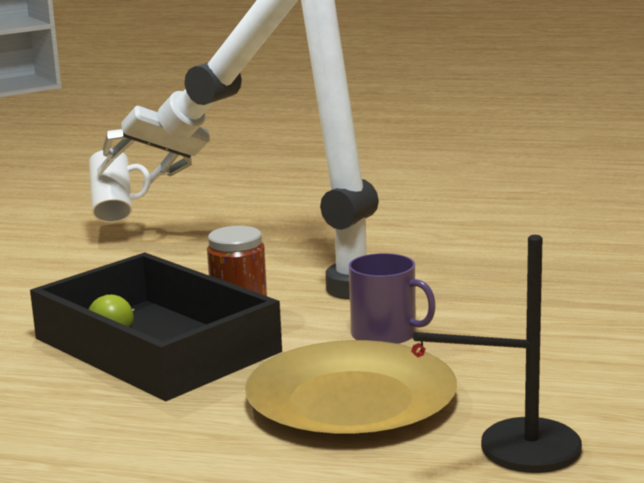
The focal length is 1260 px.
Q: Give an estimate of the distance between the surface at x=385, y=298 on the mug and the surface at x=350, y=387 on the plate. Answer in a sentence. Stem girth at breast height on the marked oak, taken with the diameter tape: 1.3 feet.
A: The 3D distance between the surface at x=385, y=298 on the mug and the surface at x=350, y=387 on the plate comes to 0.5 feet.
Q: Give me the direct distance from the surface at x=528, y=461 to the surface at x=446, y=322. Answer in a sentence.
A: Going straight from the surface at x=528, y=461 to the surface at x=446, y=322 covers 1.4 feet.
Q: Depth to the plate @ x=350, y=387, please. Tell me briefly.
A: Measured from the camera, the plate @ x=350, y=387 is 5.2 feet away.
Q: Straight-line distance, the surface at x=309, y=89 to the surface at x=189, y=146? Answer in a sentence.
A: A string stretched from the surface at x=309, y=89 to the surface at x=189, y=146 would measure 4 feet.
